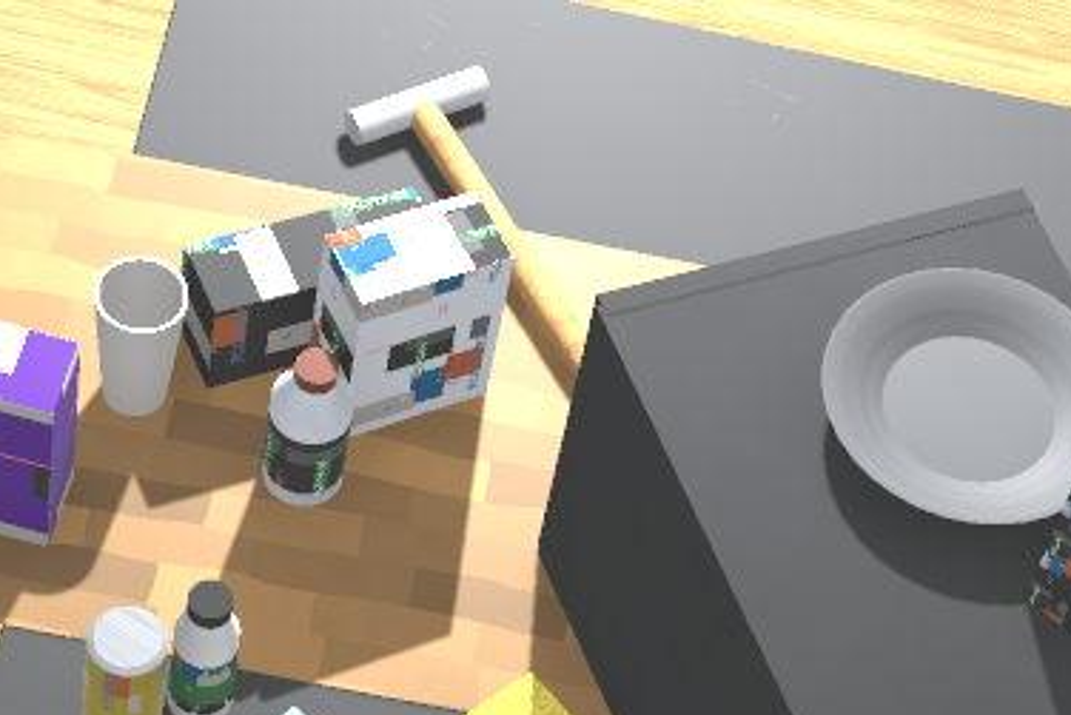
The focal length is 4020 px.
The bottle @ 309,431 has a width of 5 cm.
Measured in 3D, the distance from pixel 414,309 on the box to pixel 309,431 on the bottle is 11 cm.
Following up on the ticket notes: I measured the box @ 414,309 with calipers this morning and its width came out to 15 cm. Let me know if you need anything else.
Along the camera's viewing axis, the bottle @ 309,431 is 272 cm out.
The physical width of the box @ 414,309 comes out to 15 cm.
